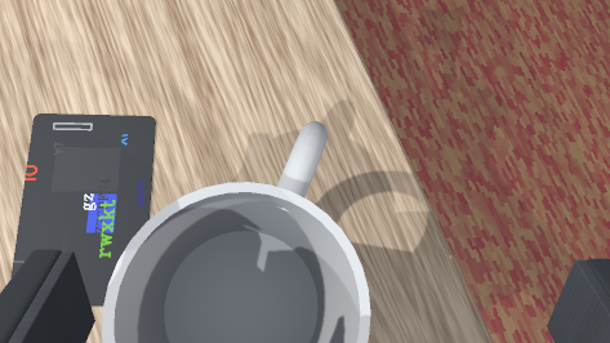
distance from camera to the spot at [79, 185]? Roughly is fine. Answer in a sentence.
It's about 0.23 meters away.
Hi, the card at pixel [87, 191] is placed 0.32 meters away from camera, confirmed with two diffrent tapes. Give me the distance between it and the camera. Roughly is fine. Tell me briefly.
0.32 meters, as you mentioned.
